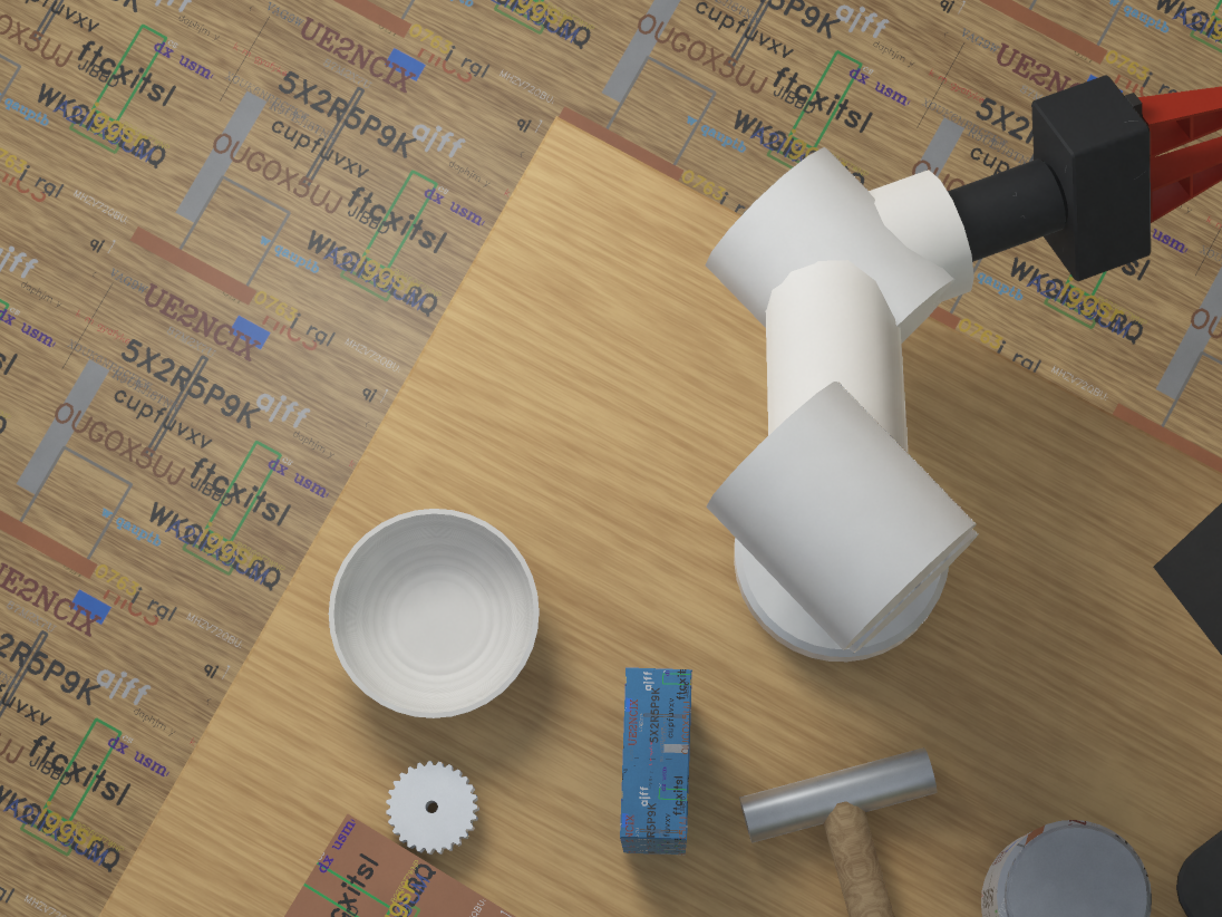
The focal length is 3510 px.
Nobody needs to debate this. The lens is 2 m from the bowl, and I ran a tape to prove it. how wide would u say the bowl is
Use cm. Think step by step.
Depth = 200.0 cm (your figure)
Endpoints: (359, 687), (507, 539)
Span in pixels = √((507 - 359)² + (687 - 539)²) = 209 px
True span = depth · span in pixels / focal length = 200.0 · 209 / 3510 = 11.9 cm
